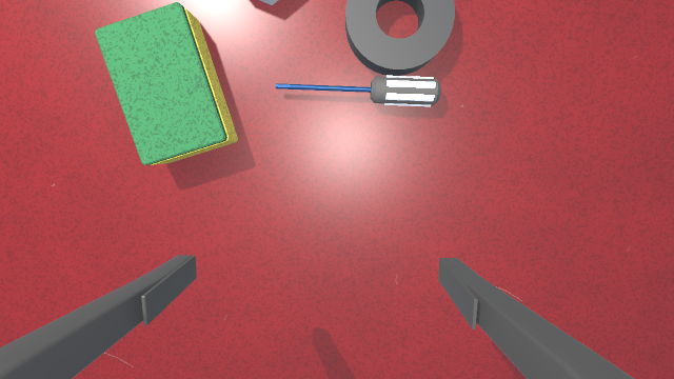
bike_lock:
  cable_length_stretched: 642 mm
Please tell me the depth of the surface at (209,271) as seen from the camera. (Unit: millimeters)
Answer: That's 265 mm.
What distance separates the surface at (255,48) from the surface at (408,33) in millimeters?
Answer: About 111 mm, straight-line.
